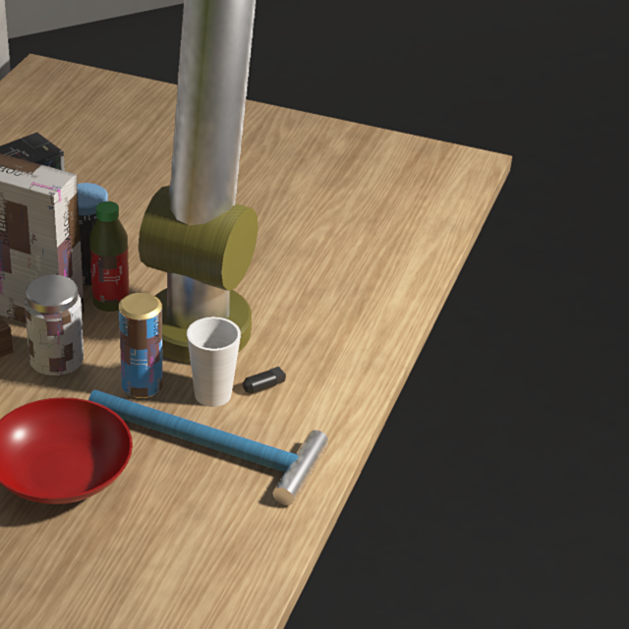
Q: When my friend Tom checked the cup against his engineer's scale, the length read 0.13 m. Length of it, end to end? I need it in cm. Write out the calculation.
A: Real size = 13.0 cm, as given
No estimate is needed, so the answer is 13.0 cm.
